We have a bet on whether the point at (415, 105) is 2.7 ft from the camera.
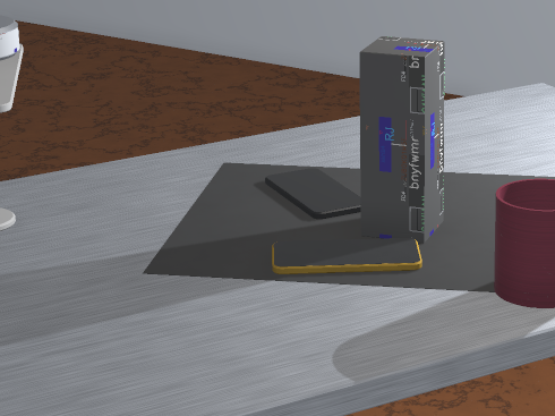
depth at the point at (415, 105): 5.5 ft
